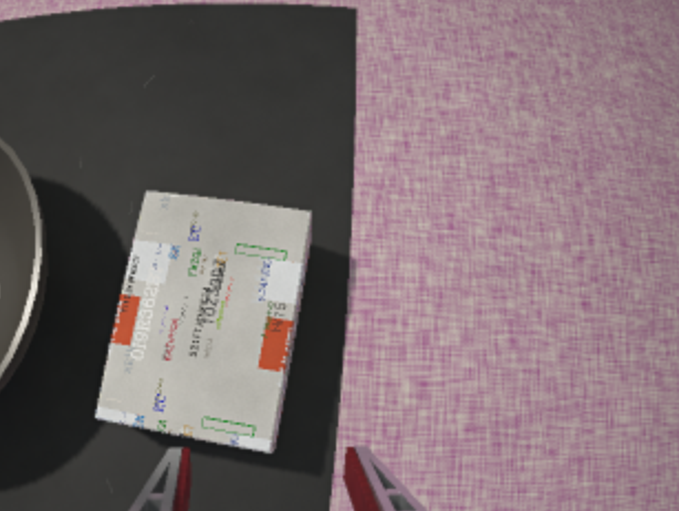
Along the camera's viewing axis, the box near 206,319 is 223 mm out.
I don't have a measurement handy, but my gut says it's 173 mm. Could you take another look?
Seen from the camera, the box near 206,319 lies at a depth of 223 mm.
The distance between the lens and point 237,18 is 323 mm.
